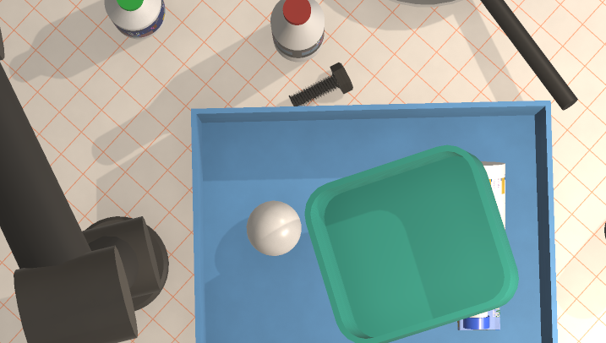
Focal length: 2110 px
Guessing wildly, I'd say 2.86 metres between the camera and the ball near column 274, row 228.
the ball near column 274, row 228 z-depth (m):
2.39
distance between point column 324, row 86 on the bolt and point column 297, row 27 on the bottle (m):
0.18
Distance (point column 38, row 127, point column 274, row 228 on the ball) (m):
0.31
